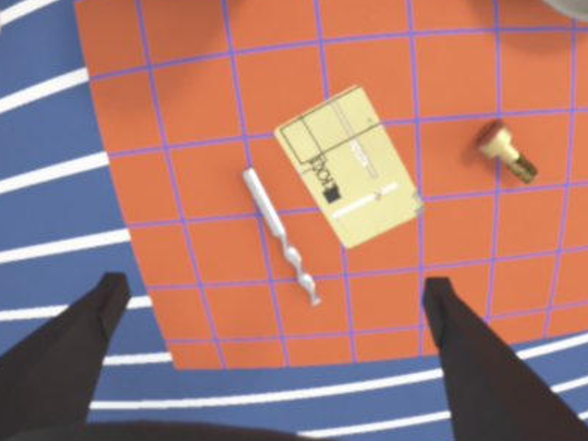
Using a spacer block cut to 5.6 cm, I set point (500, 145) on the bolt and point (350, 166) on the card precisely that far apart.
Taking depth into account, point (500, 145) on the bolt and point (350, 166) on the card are 5.6 cm apart.
